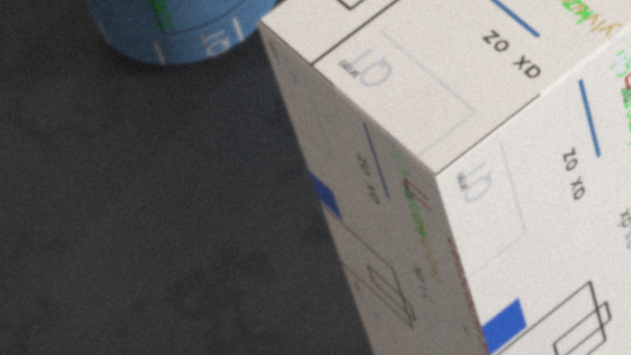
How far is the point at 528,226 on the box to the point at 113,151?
28.8 centimeters.
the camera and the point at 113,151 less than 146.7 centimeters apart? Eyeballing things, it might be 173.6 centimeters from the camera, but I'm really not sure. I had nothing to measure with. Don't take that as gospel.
Yes.
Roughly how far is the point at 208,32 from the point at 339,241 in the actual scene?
20.7 centimeters.
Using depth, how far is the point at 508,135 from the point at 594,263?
6.4 centimeters.
